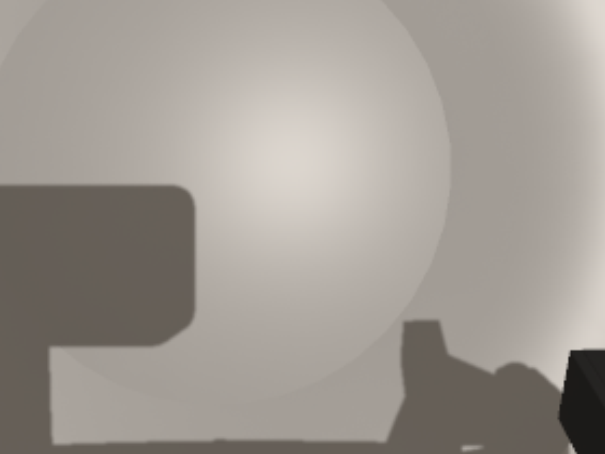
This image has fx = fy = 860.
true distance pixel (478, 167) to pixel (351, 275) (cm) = 4.2
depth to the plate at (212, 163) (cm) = 21.3
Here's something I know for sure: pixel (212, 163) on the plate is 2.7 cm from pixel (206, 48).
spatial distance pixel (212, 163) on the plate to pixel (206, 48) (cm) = 2.7
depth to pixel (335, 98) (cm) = 20.2
